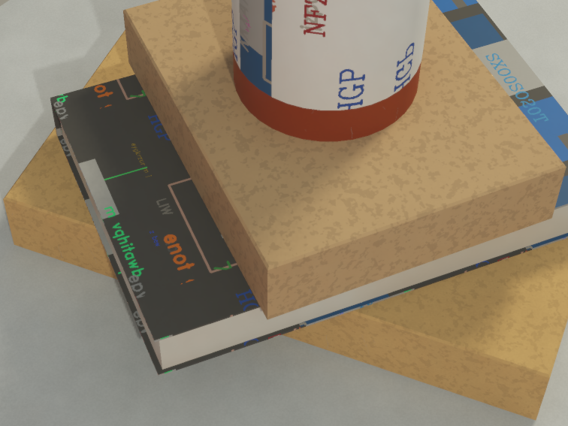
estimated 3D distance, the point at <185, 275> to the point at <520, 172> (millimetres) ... 118
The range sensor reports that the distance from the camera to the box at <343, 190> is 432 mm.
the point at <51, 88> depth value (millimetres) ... 582
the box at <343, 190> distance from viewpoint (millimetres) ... 432
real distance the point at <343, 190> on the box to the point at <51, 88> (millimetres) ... 205
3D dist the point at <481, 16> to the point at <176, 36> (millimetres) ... 139
